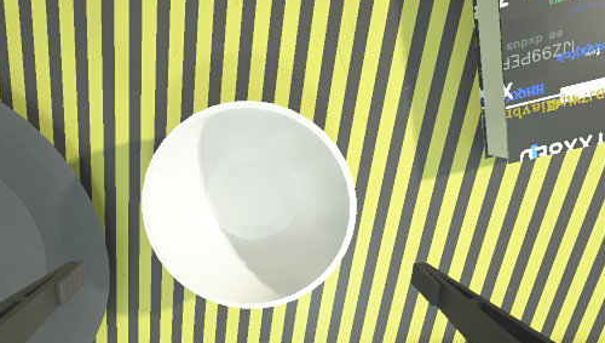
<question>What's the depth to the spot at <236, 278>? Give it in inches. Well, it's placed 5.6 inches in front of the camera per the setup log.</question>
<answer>5.6</answer>
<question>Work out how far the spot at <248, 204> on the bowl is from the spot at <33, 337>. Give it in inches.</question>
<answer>5</answer>
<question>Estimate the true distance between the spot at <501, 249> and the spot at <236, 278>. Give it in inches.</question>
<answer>4.7</answer>
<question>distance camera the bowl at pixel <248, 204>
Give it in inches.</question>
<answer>6.1</answer>
